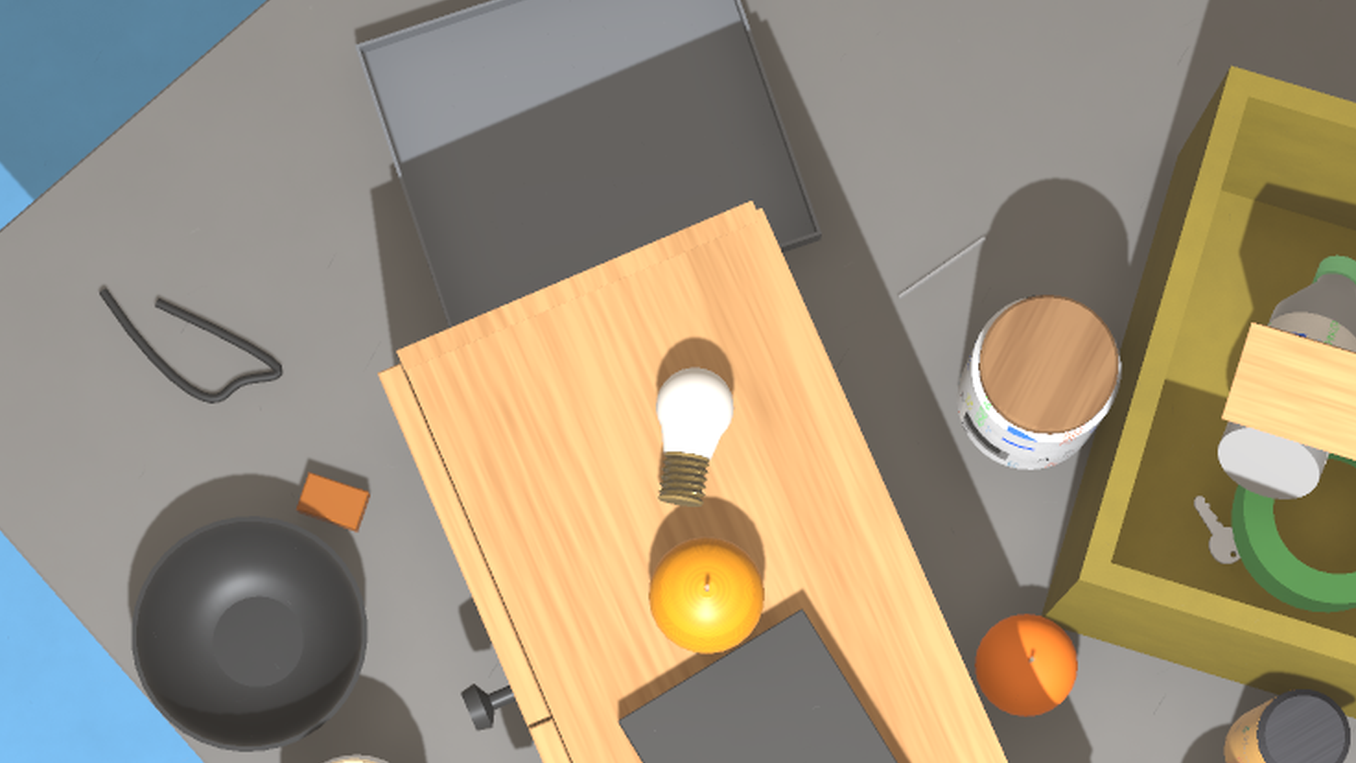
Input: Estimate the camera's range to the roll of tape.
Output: Along the camera's viewing axis, the roll of tape is 2.23 m out.
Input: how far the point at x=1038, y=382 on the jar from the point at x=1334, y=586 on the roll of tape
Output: The Euclidean distance from the point at x=1038, y=382 on the jar to the point at x=1334, y=586 on the roll of tape measures 0.22 m.
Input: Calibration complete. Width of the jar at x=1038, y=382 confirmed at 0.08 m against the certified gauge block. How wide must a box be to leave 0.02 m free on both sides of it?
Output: That would be 0.12 m.
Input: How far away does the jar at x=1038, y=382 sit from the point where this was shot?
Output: The jar at x=1038, y=382 sits 2.07 m from the camera.
